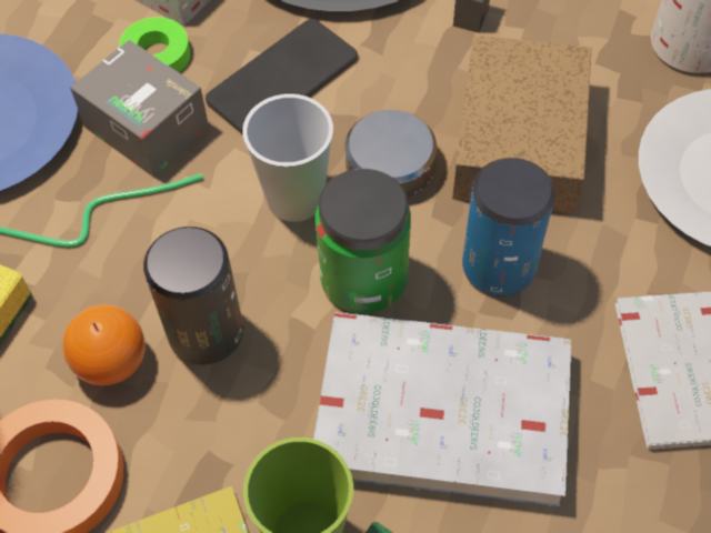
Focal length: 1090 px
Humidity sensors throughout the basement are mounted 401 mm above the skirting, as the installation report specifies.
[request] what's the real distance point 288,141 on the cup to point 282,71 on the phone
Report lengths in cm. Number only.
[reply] 12.4
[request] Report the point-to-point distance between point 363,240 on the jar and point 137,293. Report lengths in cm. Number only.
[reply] 23.4
